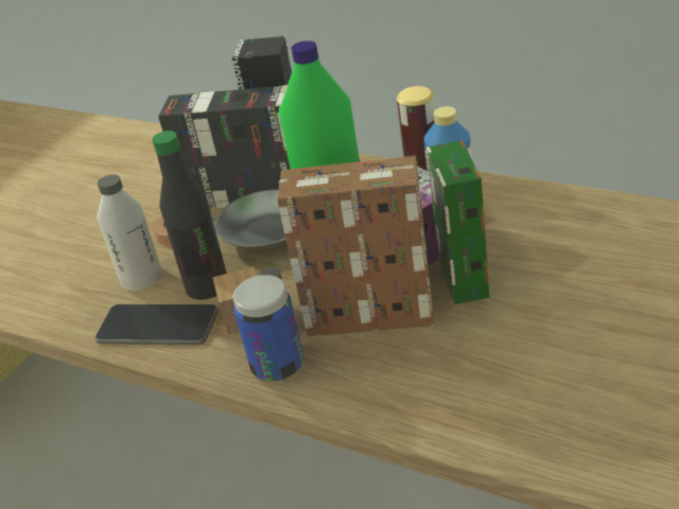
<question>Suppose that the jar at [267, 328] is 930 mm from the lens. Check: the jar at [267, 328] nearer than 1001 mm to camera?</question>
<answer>Yes</answer>
